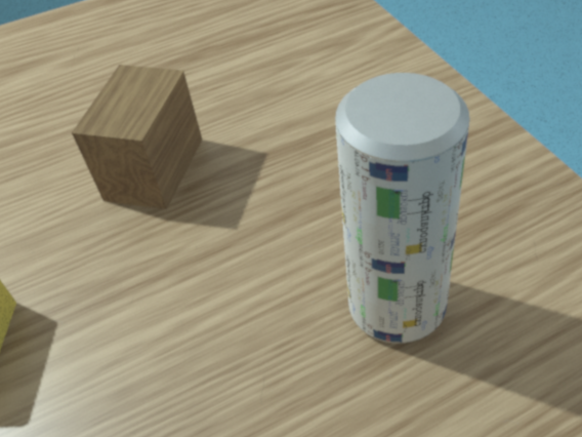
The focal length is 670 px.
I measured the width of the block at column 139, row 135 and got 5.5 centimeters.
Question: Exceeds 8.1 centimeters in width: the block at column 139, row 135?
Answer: Nope

